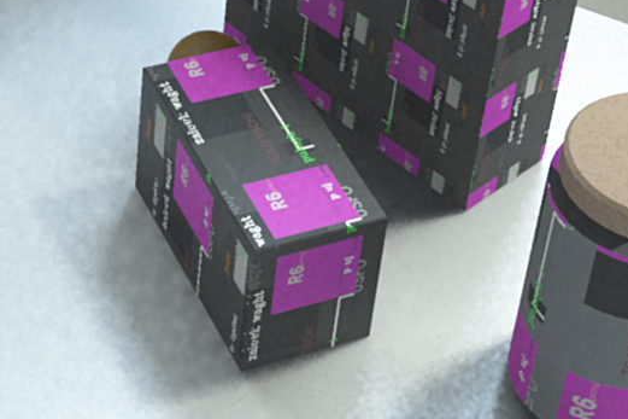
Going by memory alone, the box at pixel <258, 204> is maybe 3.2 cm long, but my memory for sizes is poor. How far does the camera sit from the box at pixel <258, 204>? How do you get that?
Real size ≈ 14.3 cm
Endpoints: (180, 59), (341, 343)
Size in the image = sqrt((341 - 180)^2 + (343 - 59)^2) = 326 px
Focal length ≈ 2410 px
Depth = focal length * real size / size in the image = 2410 * 14.3 / 326 = 105.7 cm
